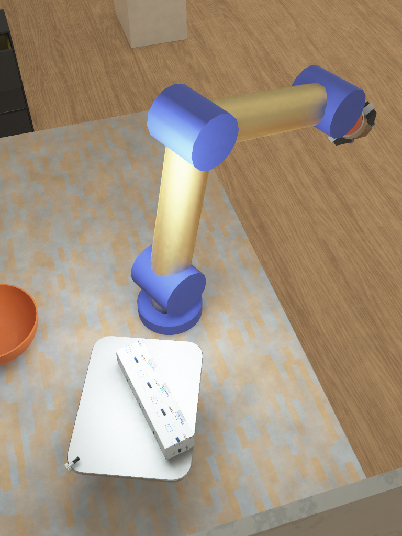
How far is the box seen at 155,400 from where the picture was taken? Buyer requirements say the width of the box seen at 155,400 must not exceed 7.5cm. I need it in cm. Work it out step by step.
Actual span ≈ 5.2 cm
Endpoints: (139, 406), (169, 391)
Apparent span = √((169 − 139)² + (406 − 391)²) = 34 px
Focal length ≈ 640 px
Distance from the camera = focal length × actual span ÷ apparent span = 640 × 5.2 ÷ 34 = 97.9 cm
